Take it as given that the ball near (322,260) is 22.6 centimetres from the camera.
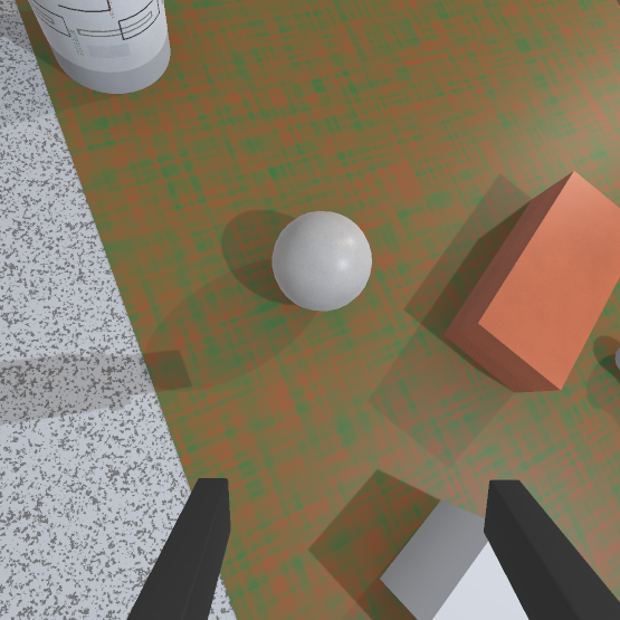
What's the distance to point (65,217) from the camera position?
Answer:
around 26.1 centimetres
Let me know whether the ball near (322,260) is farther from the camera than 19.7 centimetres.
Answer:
yes
